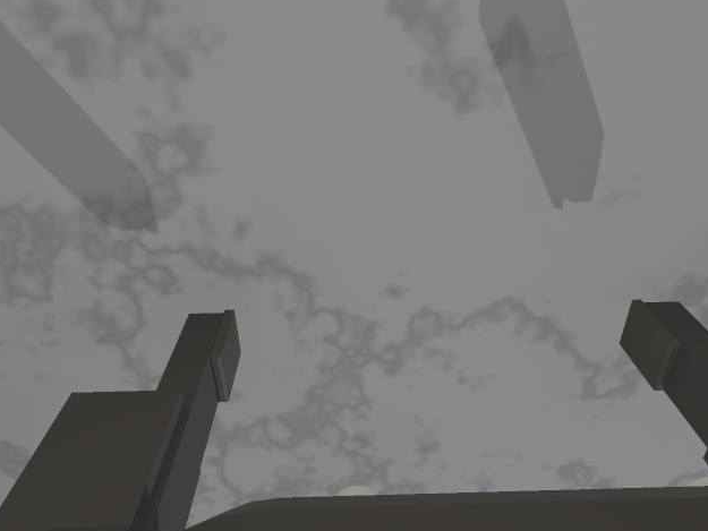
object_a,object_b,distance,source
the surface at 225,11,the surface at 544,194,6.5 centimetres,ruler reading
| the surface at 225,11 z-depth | 8.4 centimetres |
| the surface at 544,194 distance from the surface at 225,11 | 6.5 centimetres |
